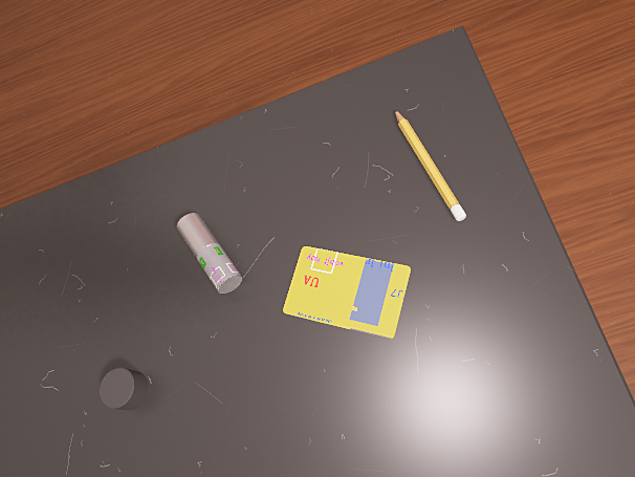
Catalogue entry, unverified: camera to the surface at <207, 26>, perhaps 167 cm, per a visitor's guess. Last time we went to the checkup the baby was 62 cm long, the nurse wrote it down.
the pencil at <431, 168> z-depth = 42 cm.
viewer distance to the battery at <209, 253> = 44 cm.
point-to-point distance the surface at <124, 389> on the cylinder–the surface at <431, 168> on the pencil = 28 cm.
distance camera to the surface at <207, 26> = 186 cm.
